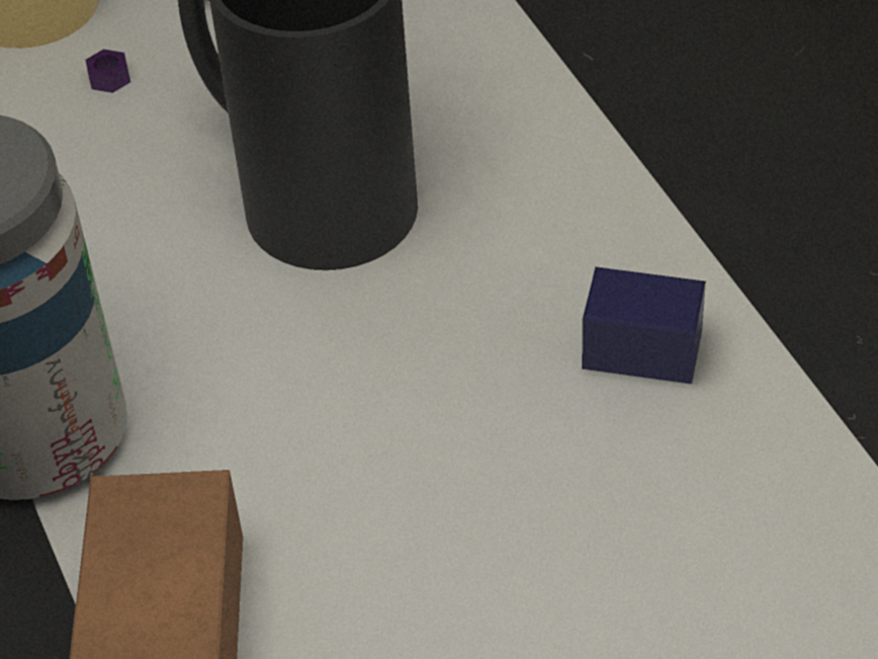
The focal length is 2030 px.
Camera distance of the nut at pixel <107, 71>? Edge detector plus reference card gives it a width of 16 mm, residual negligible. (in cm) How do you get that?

Real size ≈ 1.6 cm (from the question)
Opposite edges: (88, 75), (126, 66)
Apparent size = √((126 − 88)² + (75 − 66)²) = 39 px
Depth = focal length × real size / apparent size = 2030 × 1.6 / 39 = 83.3 cm
